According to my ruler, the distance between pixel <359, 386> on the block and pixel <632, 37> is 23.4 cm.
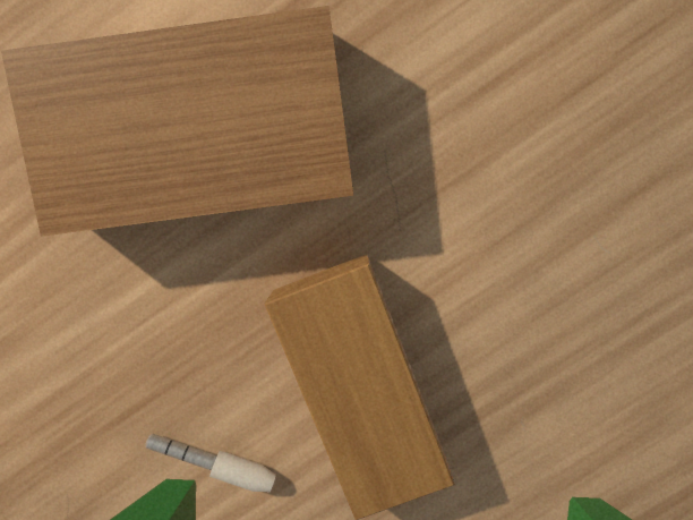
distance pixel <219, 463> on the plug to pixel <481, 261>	18.8 cm
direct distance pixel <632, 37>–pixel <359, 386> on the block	23.4 cm
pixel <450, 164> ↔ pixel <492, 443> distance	16.6 cm
